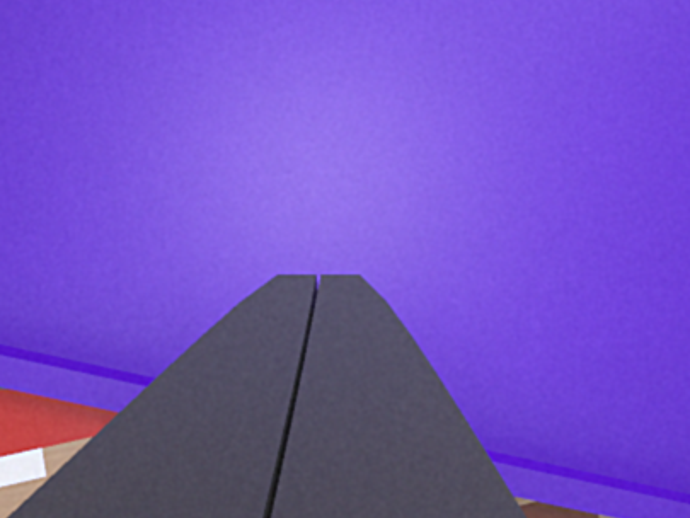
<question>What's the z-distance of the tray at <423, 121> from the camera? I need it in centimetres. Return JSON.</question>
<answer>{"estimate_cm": 16.6}</answer>
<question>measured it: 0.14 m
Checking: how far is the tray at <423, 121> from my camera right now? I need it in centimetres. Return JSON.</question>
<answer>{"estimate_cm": 14}</answer>
